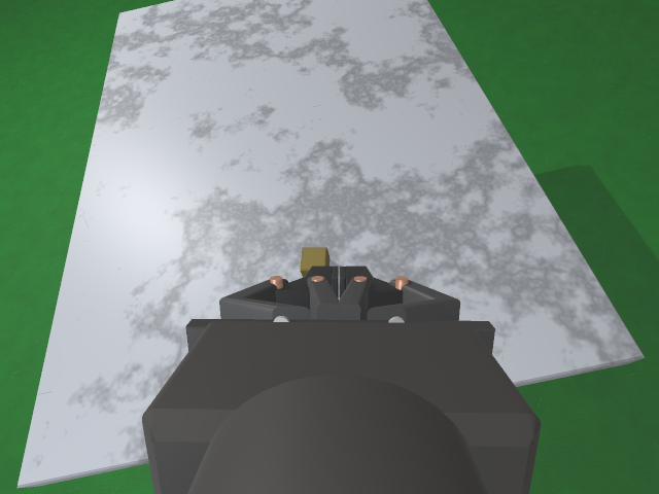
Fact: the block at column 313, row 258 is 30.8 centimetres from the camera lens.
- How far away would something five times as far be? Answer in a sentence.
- That comes to 154 centimetres.
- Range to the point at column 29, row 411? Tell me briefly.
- 77.7 centimetres.
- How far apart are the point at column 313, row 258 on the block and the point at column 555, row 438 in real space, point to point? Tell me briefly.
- 61.5 centimetres
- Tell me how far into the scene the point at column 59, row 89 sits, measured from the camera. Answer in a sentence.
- That's 135.4 centimetres.
